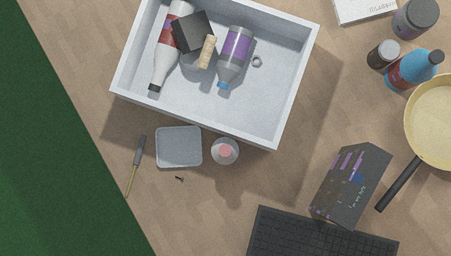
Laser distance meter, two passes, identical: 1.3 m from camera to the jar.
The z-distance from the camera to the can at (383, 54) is 1.3 m.
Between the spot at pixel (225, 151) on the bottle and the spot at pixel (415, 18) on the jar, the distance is 0.5 m.
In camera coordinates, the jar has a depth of 1.3 m.
